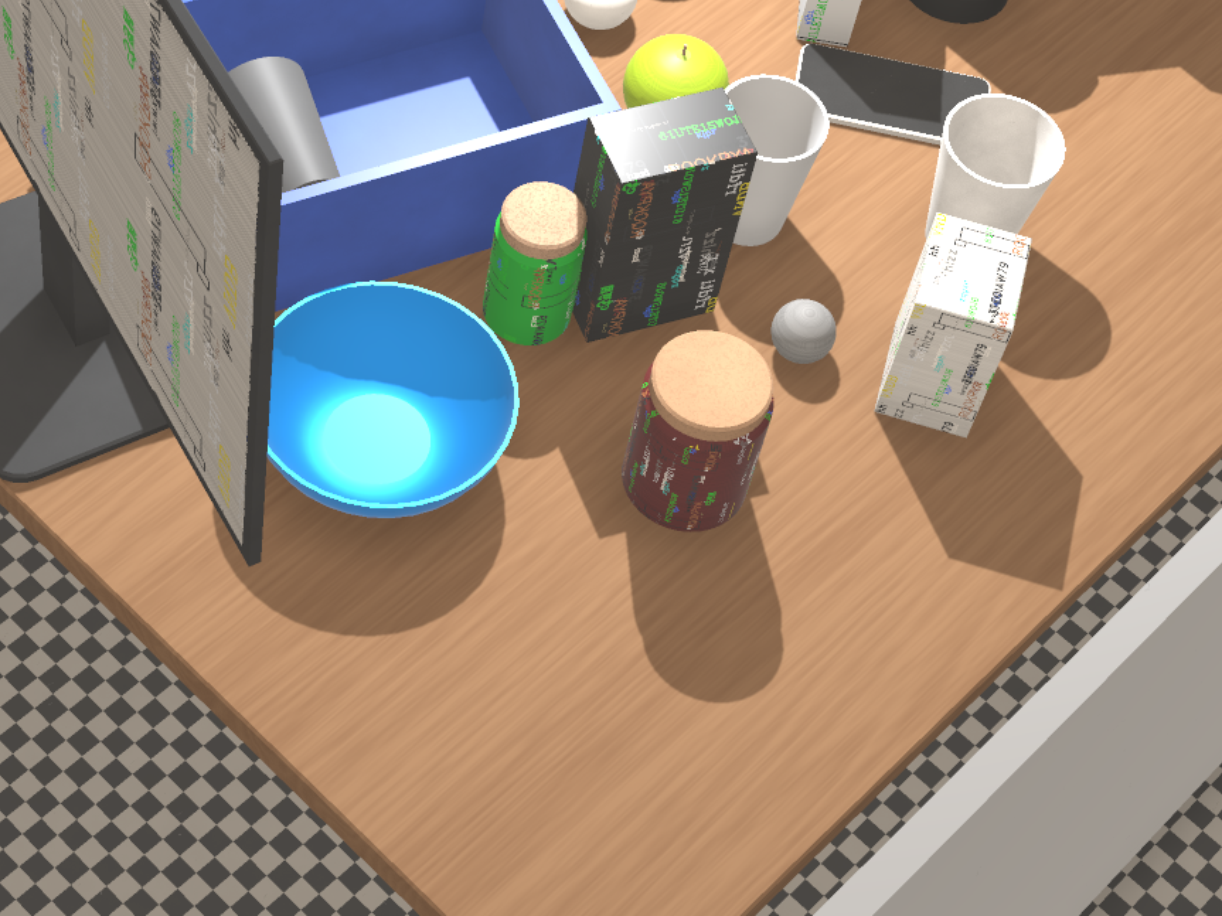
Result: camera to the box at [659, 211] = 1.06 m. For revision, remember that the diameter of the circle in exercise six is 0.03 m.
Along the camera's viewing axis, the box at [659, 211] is 1.06 m out.
